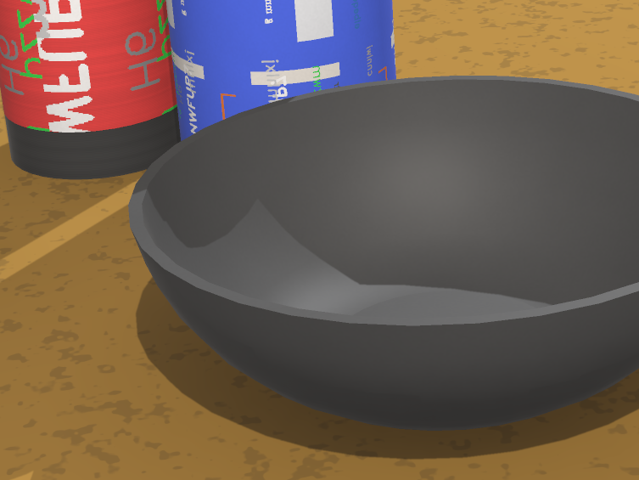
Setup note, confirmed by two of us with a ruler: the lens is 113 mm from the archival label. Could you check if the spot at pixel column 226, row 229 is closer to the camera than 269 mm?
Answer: No
